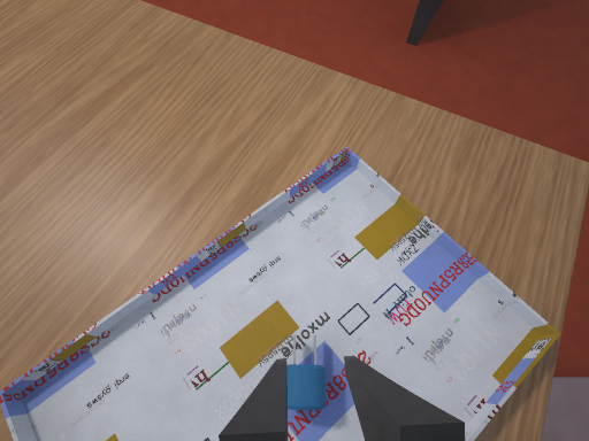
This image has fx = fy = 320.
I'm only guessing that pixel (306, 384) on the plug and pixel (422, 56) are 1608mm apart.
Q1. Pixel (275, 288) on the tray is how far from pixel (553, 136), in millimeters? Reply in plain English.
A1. approx 1348mm

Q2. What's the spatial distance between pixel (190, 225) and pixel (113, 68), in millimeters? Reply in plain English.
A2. About 213mm, straight-line.

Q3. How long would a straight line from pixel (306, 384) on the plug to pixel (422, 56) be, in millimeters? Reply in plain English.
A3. Estimated: 1480mm.

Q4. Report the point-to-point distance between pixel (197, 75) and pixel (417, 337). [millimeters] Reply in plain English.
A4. Roughly 313mm in a straight line.

